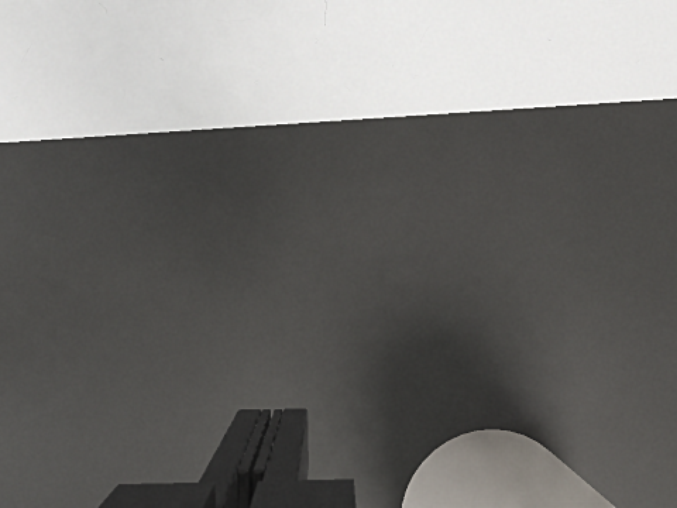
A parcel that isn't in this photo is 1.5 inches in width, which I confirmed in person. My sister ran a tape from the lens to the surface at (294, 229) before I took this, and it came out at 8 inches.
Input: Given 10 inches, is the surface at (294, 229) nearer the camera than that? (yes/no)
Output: Yes
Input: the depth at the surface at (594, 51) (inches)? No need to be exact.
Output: 8
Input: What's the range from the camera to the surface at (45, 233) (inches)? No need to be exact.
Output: 8
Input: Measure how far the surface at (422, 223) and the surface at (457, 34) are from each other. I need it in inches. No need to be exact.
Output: 4
